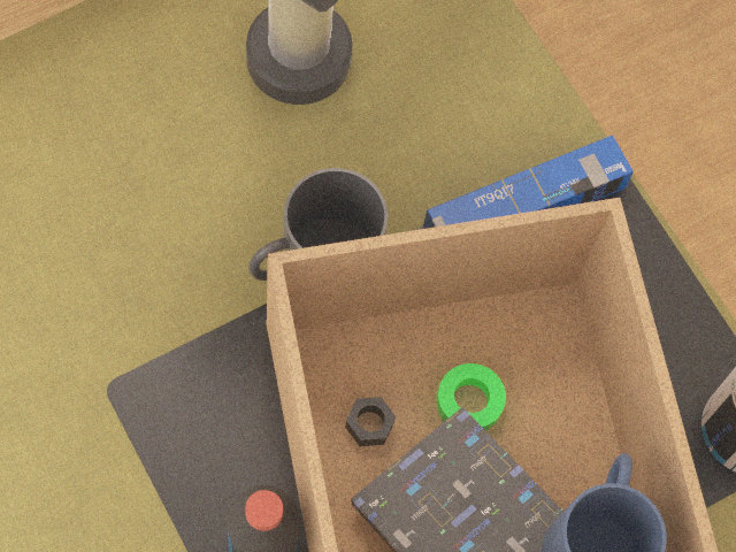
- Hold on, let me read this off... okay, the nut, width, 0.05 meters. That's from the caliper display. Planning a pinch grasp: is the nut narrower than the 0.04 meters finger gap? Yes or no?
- No
